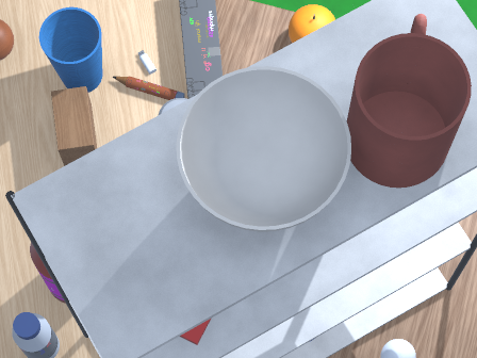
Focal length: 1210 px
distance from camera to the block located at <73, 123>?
Around 151.8 centimeters
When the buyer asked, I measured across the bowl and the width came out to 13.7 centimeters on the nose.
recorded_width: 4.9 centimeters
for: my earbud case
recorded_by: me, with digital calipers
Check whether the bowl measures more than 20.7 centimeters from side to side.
No
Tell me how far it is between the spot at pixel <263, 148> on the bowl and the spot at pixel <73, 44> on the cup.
Around 62.9 centimeters
